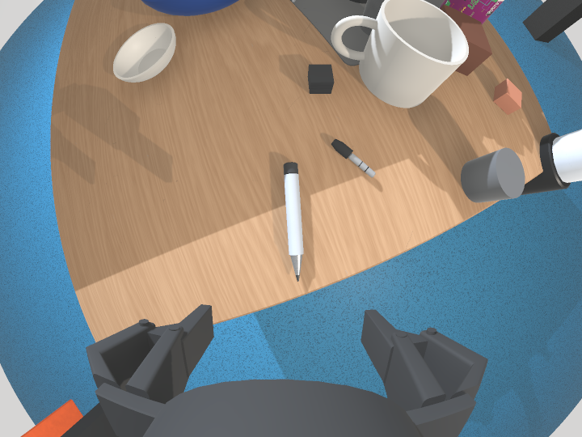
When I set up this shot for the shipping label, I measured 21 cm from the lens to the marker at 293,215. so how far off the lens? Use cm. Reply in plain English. The marker at 293,215 has a depth from the camera of 21 cm.
